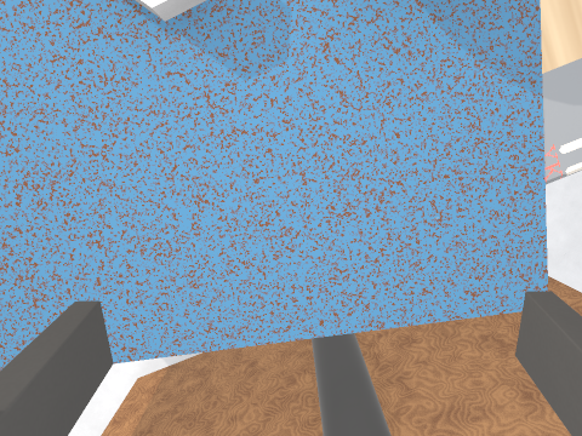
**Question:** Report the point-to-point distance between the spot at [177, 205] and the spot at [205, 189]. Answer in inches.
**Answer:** 0.5 inches.

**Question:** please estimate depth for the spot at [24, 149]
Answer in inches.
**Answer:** 7 inches.

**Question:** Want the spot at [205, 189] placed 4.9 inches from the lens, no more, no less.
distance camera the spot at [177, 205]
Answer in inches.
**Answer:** 7.2 inches.

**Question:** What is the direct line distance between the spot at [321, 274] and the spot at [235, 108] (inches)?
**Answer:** 3 inches.

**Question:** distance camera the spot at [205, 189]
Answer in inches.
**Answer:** 7.2 inches.

